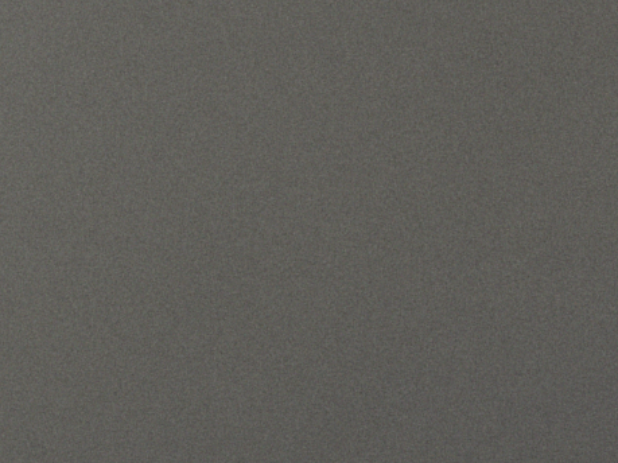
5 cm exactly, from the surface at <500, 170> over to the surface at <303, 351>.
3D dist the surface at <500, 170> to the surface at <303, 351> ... 5 cm.
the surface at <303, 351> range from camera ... 35 cm.
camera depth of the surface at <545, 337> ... 38 cm.
